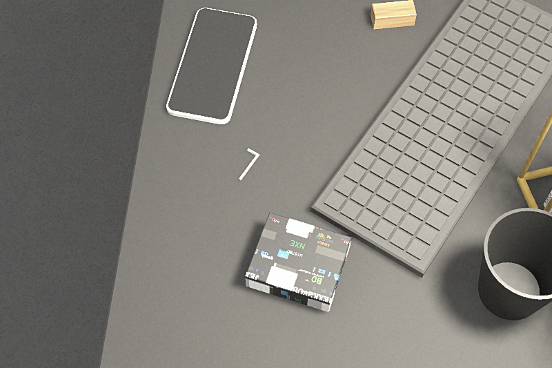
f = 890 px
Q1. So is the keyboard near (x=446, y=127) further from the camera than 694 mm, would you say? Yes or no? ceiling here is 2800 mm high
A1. yes

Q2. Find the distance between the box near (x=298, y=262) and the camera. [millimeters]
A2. around 850 mm

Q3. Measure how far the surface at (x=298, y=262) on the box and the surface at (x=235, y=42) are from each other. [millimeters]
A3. around 282 mm

